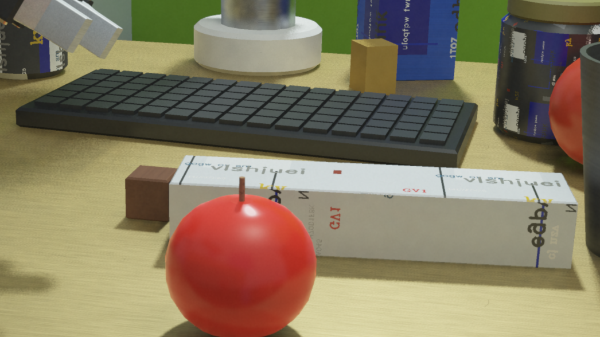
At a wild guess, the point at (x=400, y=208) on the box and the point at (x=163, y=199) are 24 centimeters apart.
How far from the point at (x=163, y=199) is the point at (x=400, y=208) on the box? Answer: 13 centimeters.
